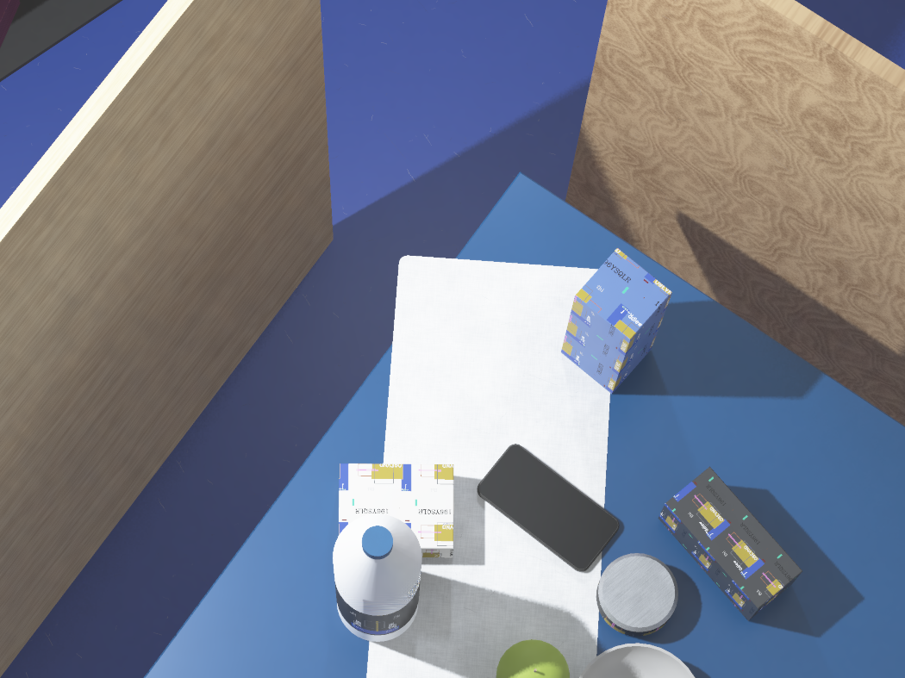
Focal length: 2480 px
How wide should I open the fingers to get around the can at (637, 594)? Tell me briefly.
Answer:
Just about 0.08 m.
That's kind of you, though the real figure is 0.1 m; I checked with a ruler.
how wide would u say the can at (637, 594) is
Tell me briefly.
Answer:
No need to estimate: it's 0.1 m.
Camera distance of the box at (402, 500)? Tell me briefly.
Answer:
3.18 m.
